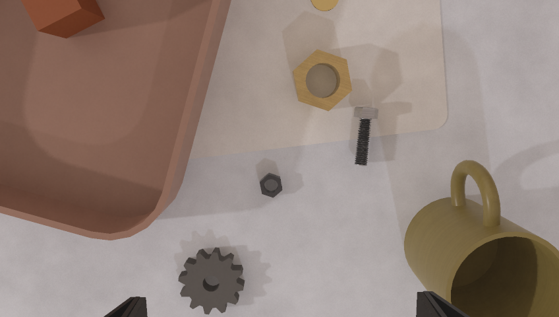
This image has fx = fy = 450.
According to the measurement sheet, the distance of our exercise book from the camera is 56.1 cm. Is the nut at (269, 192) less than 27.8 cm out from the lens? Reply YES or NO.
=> NO
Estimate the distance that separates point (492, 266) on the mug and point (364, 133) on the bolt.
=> 14.9 cm
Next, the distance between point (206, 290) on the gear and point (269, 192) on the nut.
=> 9.2 cm
